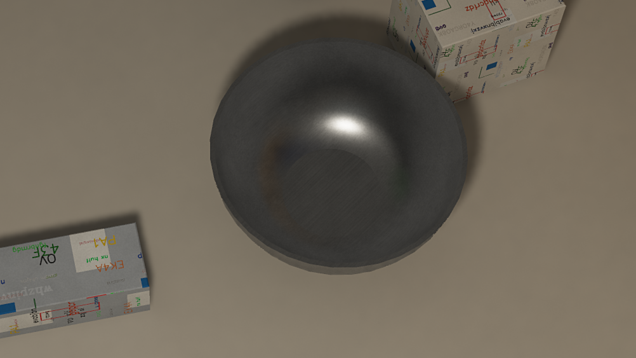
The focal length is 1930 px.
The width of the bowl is 0.15 m.
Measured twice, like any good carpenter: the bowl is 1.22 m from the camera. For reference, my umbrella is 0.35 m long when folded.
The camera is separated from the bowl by 1.22 m.
